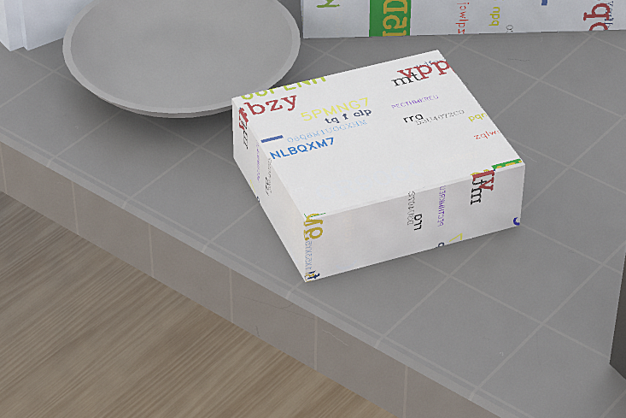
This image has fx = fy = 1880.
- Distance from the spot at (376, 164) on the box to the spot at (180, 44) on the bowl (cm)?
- about 13 cm
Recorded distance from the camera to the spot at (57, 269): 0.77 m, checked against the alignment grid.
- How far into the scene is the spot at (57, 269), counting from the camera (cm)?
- 77 cm
